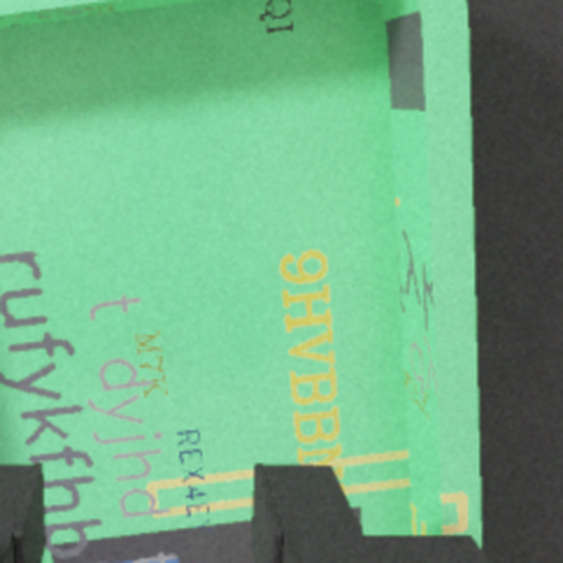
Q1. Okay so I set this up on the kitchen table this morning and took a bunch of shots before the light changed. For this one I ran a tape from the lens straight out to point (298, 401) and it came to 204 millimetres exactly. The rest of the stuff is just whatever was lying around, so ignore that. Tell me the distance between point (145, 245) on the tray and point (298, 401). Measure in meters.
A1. 0.059

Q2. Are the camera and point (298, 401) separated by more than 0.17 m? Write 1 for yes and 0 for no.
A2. 1

